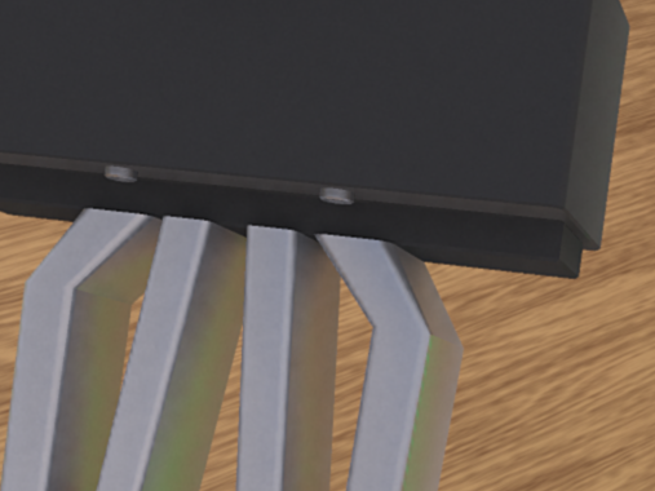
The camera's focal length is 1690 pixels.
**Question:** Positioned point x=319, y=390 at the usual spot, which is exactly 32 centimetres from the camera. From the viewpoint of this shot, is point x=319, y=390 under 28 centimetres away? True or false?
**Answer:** false

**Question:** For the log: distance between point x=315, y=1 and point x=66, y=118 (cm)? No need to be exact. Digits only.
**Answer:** 5

